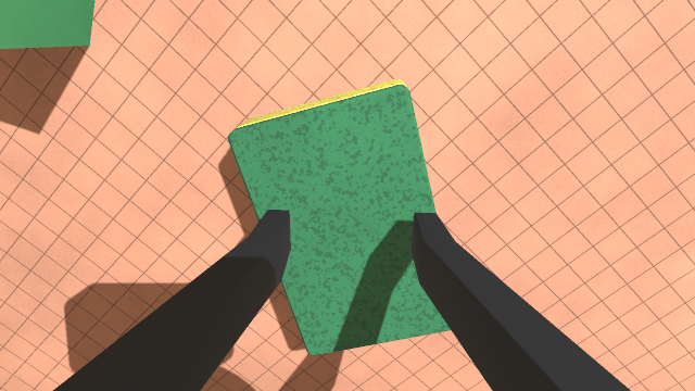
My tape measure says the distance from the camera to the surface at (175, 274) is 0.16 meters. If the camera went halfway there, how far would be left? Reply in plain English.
That comes to 0.08 meters.

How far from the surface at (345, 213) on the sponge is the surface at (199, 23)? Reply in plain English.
The distance from the surface at (345, 213) on the sponge to the surface at (199, 23) is 0.072 meters.

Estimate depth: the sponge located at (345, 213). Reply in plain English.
The sponge located at (345, 213) sits 0.125 meters from the camera.

